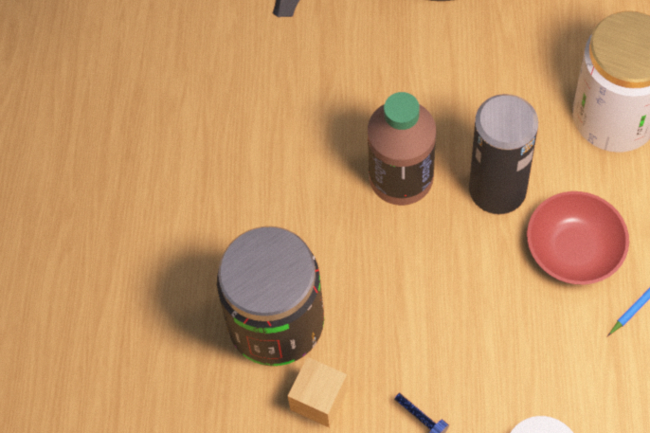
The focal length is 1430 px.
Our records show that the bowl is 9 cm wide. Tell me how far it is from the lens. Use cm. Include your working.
True size = 9.0 cm (your figure)
Endpoints: (528, 237), (628, 237)
Size in the image = 628 − 528 = 100 px
Depth = focal length × true size ÷ size in the image = 1430 × 9.0 ÷ 100 = 128.7 cm
